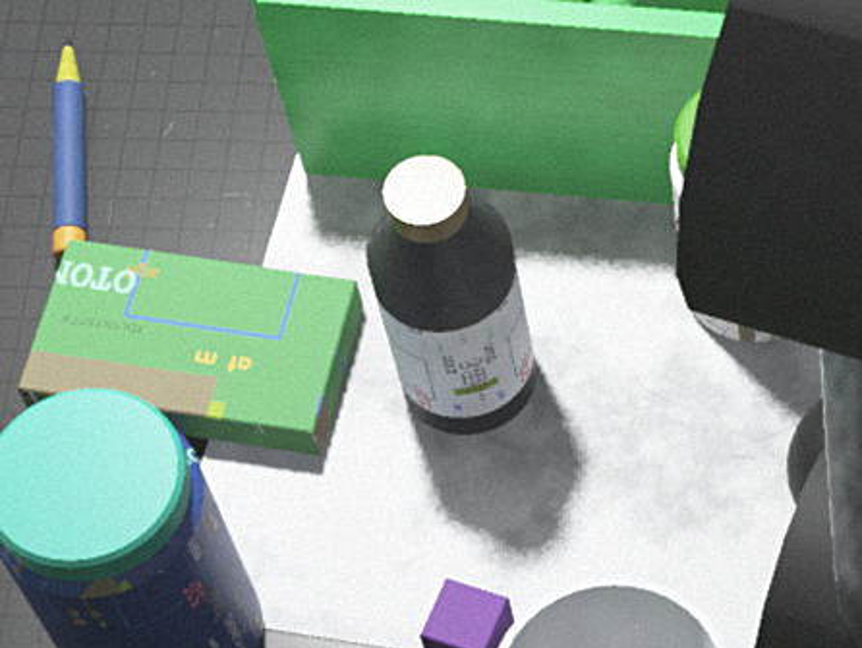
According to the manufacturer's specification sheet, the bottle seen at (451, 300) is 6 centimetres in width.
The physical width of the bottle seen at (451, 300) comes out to 6 centimetres.
